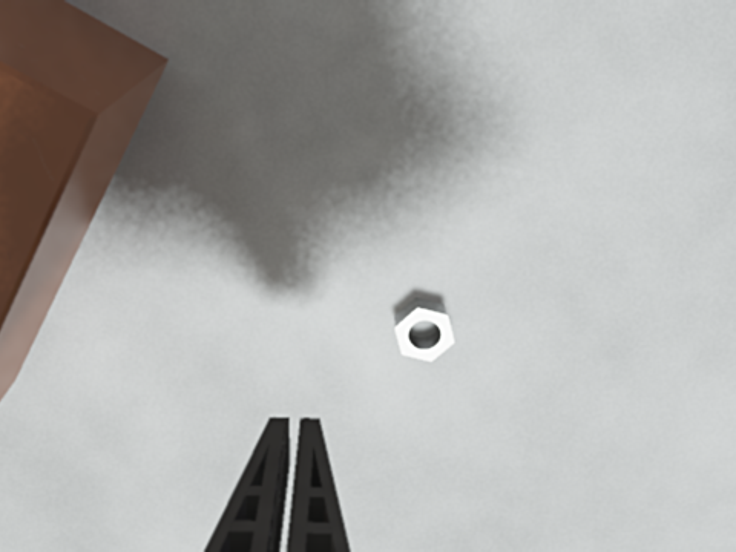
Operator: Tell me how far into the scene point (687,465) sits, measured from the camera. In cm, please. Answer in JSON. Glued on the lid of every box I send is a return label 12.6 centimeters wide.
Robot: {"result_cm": 22.2}
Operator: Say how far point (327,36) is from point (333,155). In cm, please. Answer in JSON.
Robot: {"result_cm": 2.7}
